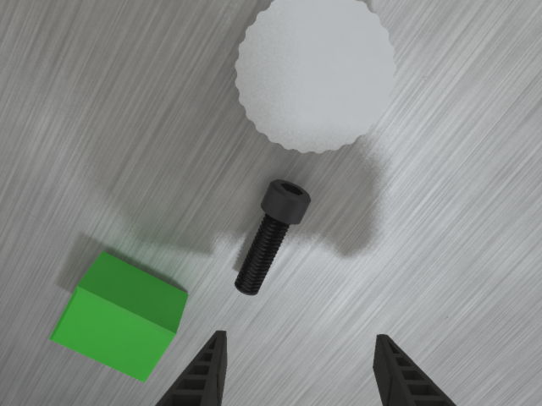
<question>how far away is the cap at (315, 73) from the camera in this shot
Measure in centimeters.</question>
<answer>16.1</answer>
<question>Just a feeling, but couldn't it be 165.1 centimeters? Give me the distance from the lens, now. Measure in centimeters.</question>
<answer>16.1</answer>
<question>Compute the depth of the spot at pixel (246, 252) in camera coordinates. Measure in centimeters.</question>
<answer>21.4</answer>
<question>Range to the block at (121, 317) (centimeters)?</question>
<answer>18.9</answer>
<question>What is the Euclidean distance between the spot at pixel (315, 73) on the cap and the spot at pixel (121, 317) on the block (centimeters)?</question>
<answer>12.2</answer>
